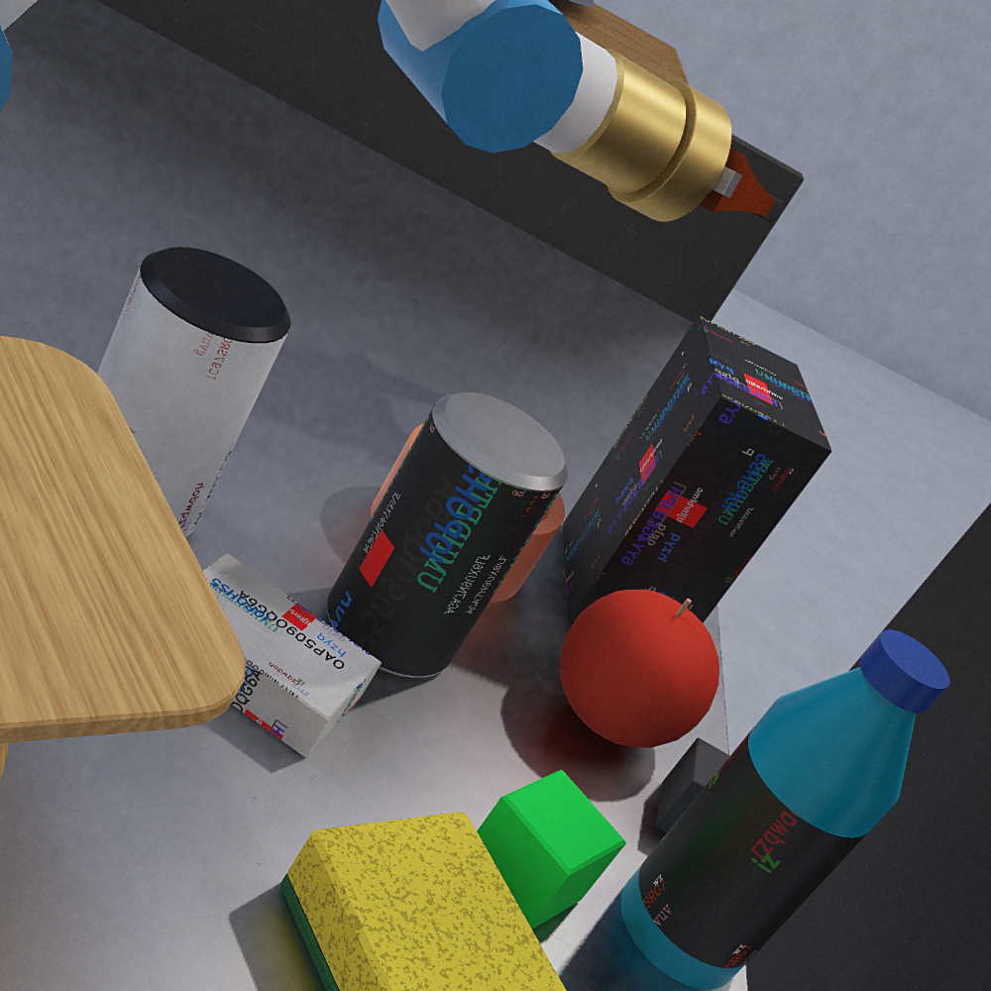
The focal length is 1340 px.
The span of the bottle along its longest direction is 171 mm.
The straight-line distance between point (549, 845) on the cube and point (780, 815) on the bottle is 88 mm.
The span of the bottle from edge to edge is 56 mm.
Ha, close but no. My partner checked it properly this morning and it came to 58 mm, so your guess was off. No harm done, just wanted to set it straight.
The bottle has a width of 58 mm.
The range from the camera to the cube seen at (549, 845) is 525 mm.
